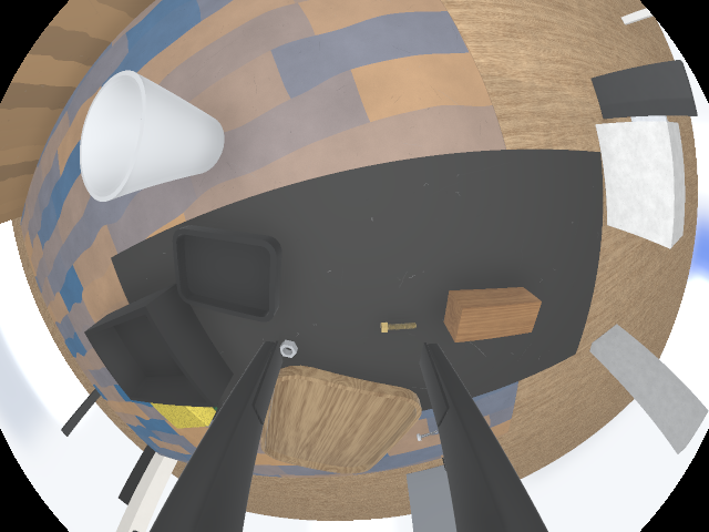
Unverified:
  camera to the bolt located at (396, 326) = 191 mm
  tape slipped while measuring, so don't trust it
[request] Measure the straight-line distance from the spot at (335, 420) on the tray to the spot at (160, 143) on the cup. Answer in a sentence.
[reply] A straight line from the spot at (335, 420) on the tray to the spot at (160, 143) on the cup would be 341 mm long.
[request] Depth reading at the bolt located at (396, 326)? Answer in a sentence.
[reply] Measured from the camera, the bolt located at (396, 326) is 220 mm away.
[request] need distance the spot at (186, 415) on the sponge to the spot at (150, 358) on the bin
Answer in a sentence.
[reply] A straight line from the spot at (186, 415) on the sponge to the spot at (150, 358) on the bin would be 102 mm long.
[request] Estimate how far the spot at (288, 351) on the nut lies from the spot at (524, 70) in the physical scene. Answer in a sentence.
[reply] Measured in 3D, the distance from the spot at (288, 351) on the nut to the spot at (524, 70) is 1300 mm.
